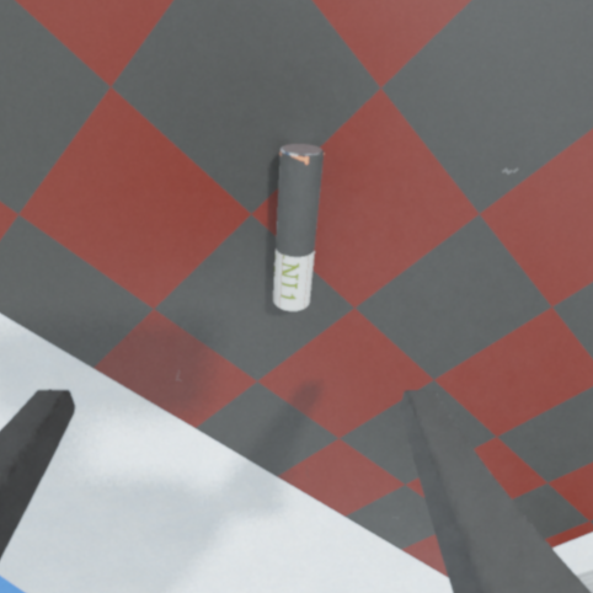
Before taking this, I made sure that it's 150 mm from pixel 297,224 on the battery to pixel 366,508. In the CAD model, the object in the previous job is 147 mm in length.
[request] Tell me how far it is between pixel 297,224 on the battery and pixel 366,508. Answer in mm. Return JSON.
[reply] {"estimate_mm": 150}
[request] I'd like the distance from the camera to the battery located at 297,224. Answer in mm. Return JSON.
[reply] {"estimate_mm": 108}
